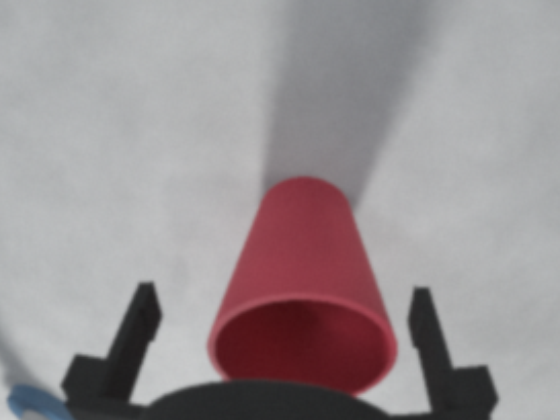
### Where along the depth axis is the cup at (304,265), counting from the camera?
~6.4 in

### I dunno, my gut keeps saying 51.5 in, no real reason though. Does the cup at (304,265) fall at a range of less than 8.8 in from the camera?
yes

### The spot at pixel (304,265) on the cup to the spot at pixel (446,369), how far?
~2.6 in

